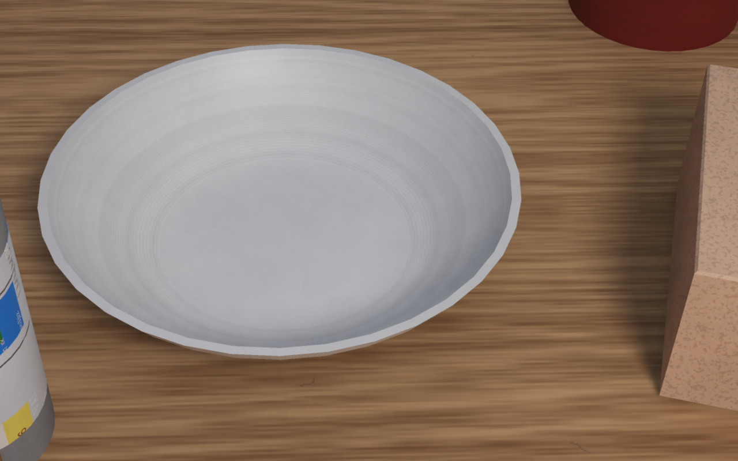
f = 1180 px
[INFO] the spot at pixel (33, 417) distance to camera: 331 millimeters
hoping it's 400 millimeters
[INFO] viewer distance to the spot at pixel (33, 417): 331 millimeters
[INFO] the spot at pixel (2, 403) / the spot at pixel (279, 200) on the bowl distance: 137 millimeters
